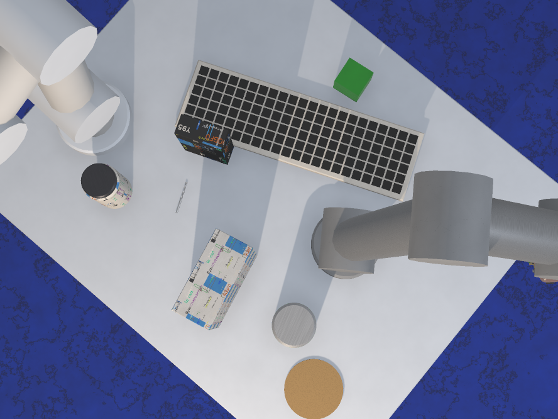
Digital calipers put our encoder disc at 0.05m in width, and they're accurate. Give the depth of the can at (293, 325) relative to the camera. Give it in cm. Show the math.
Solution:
Physical size ≈ 7.2 cm
Endpoints: (278, 309), (309, 340)
Size in the image = √((309 - 278)² + (340 - 309)²) = 44 px
Focal length ≈ 900 px
Depth = focal length × physical size / size in the image = 900 × 7.2 / 44 = 147.3 cm
